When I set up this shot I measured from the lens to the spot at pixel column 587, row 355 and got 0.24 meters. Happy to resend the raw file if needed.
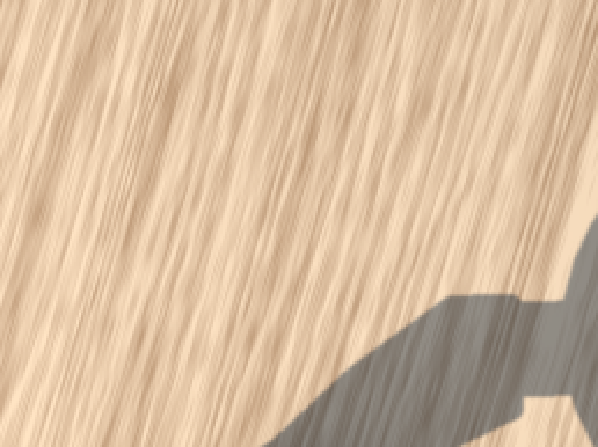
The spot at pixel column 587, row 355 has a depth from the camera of 0.24 meters.
